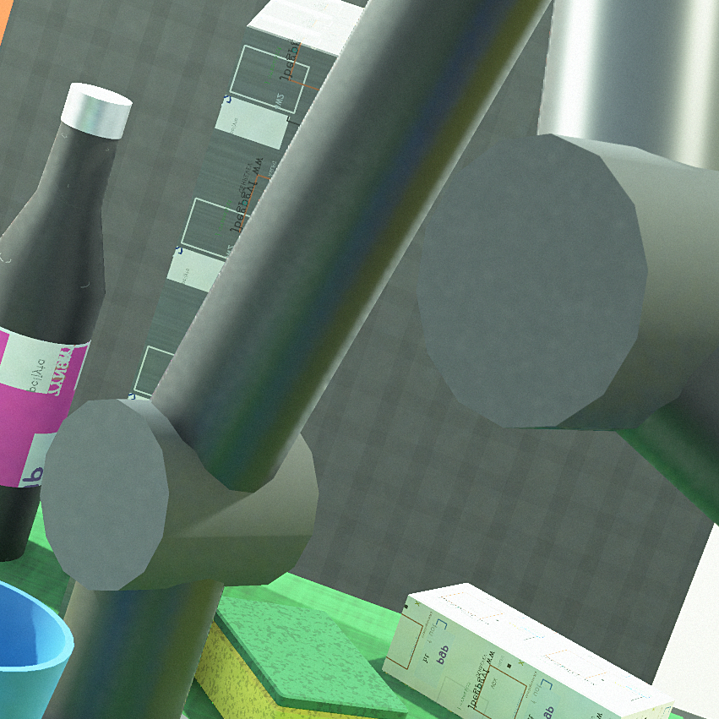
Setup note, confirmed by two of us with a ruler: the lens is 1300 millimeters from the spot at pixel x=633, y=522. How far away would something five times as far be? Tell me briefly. It works out to 6500 millimeters.
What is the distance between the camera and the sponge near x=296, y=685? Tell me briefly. Depth: 866 millimeters.
